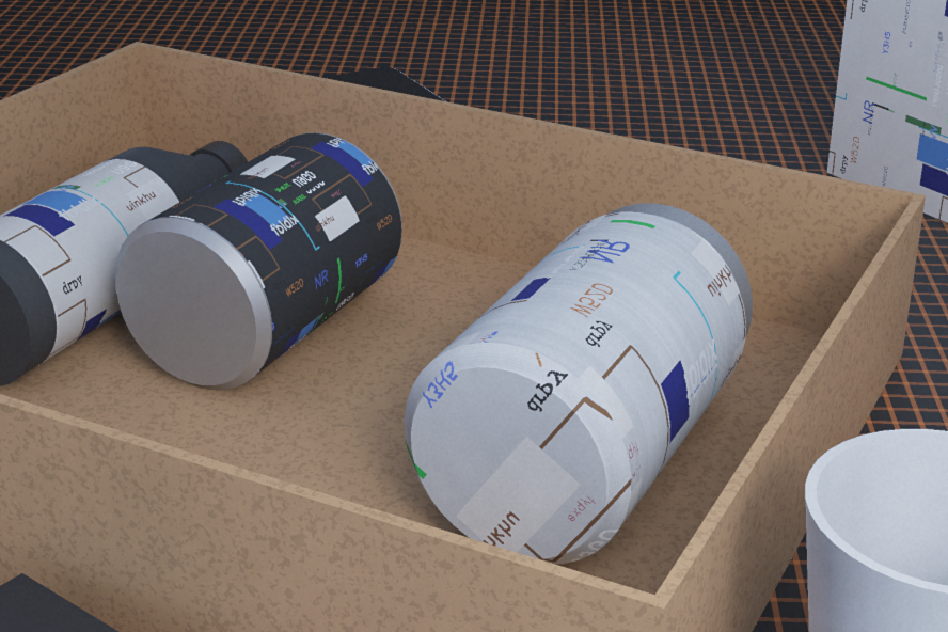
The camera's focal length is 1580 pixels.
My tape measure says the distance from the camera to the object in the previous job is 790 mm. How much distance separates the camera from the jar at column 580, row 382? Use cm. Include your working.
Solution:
Actual size ≈ 7.9 cm
Edges: (503, 296), (667, 460)
Size in the image = √((667 − 503)² + (460 − 296)²) = 232 px
Depth = focal length × actual size / size in the image = 1580 × 7.9 / 232 = 53.8 cm
